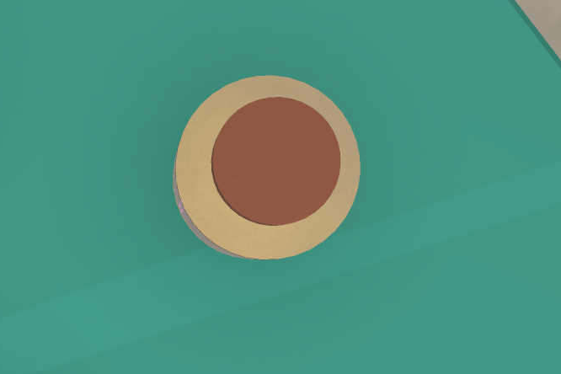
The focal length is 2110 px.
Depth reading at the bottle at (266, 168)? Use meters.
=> Roughly 0.493m.
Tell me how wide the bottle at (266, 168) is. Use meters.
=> It's about 0.046m across.
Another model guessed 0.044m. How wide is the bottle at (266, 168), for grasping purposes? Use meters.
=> About 0.046m across.
